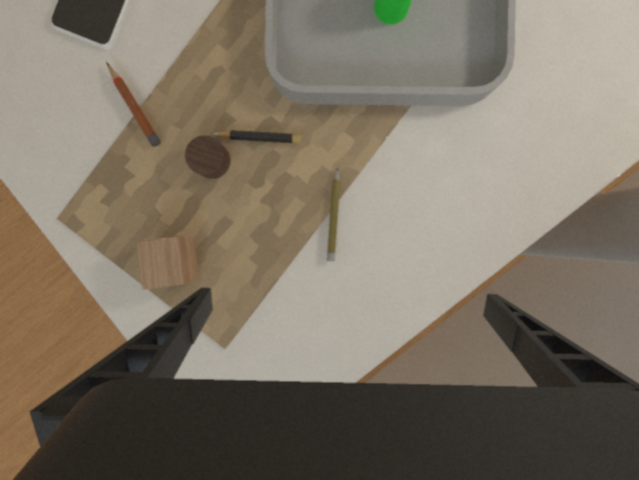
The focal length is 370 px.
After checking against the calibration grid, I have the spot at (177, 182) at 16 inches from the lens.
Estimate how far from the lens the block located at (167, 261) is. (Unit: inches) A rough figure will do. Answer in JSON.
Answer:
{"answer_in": 14}
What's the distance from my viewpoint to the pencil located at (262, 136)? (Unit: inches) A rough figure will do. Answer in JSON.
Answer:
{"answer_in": 16}
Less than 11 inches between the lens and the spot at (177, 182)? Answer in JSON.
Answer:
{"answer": false}
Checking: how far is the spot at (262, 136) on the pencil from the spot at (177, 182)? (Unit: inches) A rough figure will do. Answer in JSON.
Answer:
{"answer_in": 4}
